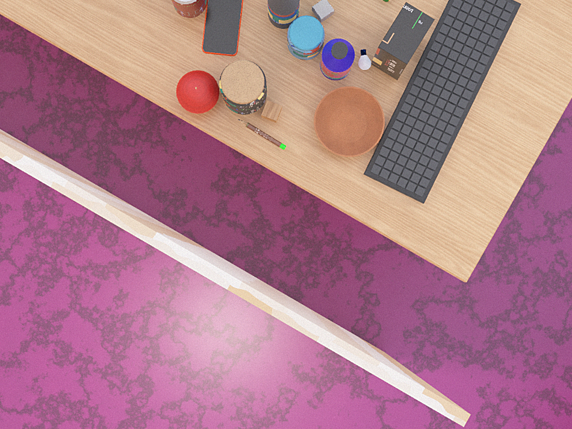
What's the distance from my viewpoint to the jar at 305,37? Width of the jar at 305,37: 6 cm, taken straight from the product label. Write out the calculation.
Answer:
Real size ≈ 6.0 cm (as stated)
Edges: (287, 37), (324, 37)
Size in pixels = 324 - 287 = 37 px
Focal length ≈ 1130 px
Depth = focal length × real size / size in pixels = 1130 × 6.0 / 37 = 183.2 cm
